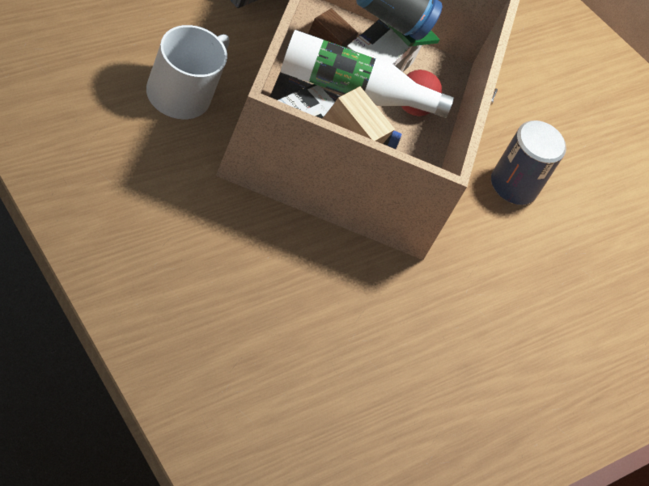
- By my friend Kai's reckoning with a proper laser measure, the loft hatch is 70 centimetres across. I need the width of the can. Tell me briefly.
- Maybe 7 centimetres.
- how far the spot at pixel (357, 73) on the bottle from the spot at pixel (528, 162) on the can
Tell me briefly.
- Somewhere around 27 centimetres.
